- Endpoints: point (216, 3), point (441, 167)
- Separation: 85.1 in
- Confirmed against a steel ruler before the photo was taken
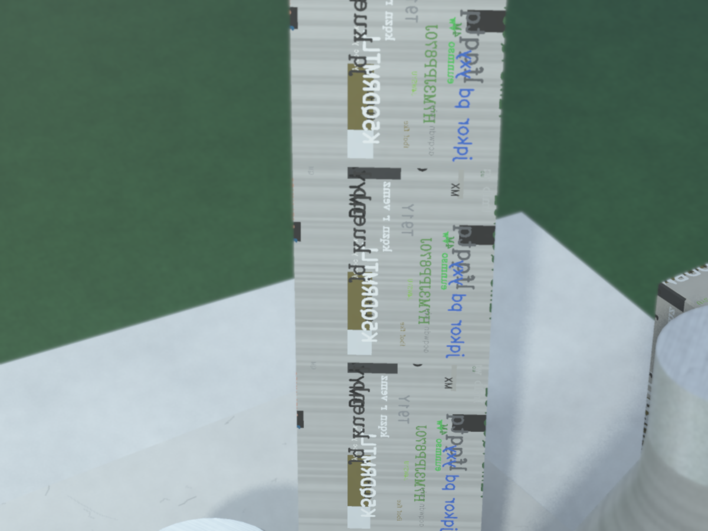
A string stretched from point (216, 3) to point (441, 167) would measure 85.1 in.
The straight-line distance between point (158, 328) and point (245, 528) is 11 in.
